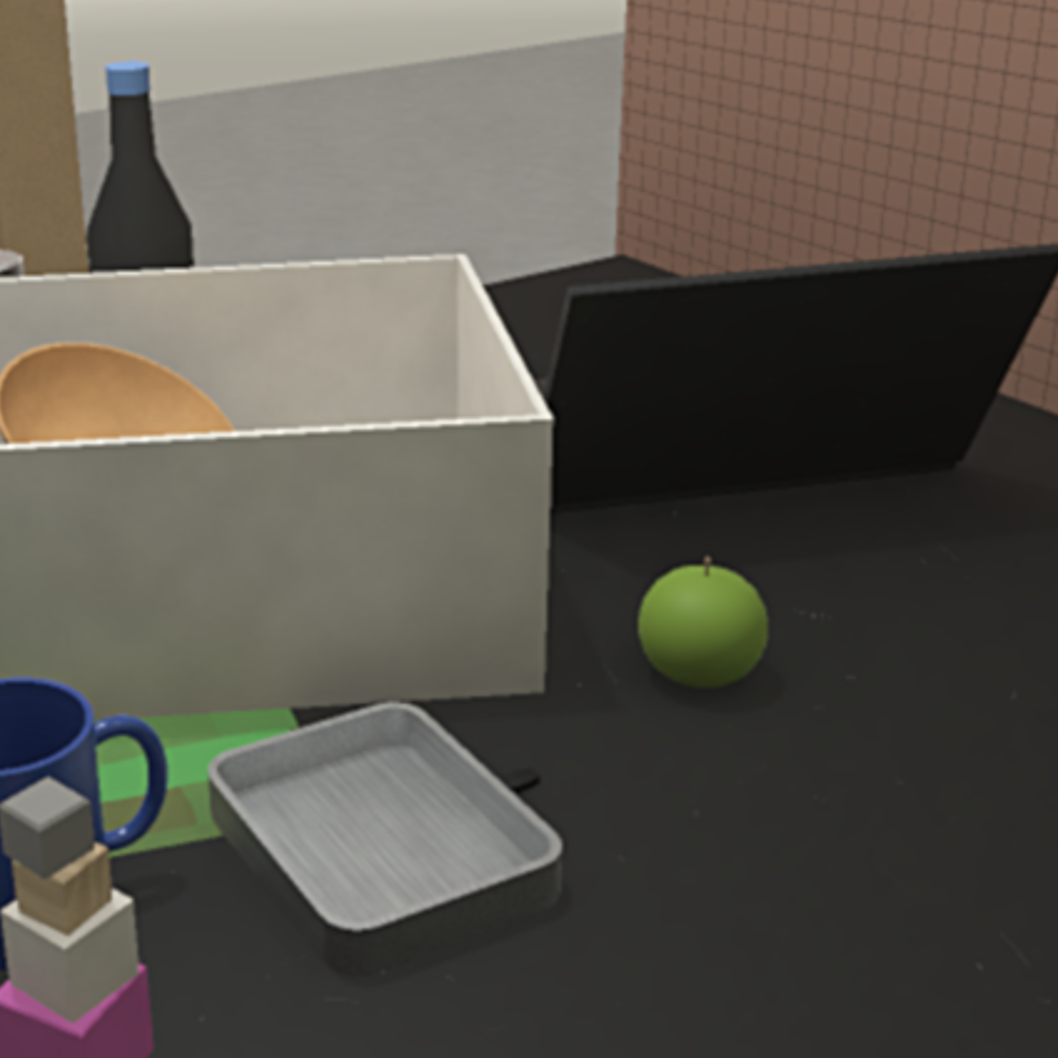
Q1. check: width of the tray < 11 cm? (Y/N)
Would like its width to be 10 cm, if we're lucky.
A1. N.

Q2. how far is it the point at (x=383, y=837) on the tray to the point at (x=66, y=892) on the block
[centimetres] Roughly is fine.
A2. 27 cm.

